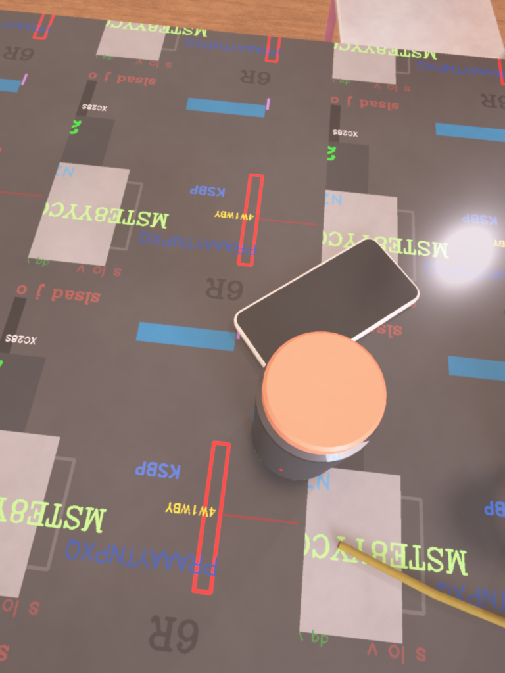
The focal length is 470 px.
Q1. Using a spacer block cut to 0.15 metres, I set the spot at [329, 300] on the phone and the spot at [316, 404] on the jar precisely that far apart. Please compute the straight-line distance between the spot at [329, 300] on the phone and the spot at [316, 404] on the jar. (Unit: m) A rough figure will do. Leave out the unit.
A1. 0.15

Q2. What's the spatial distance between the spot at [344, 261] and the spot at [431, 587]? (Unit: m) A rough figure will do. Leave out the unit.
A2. 0.22

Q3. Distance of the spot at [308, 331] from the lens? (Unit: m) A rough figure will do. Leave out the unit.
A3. 0.33

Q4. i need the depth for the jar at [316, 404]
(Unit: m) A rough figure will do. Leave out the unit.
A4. 0.2

